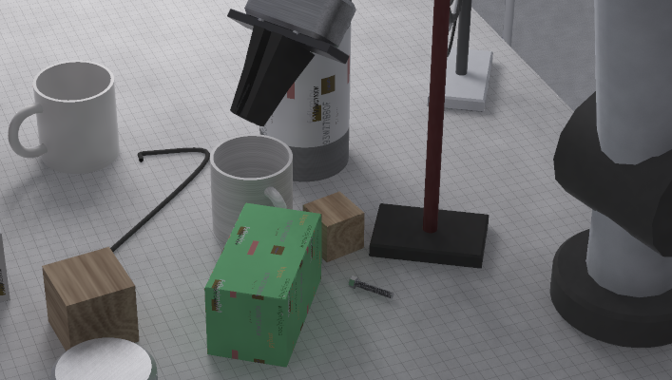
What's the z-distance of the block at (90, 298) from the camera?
Around 135 centimetres
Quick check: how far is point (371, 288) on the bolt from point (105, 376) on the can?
Around 27 centimetres
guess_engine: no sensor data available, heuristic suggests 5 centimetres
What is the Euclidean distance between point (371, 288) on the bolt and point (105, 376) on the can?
Around 27 centimetres
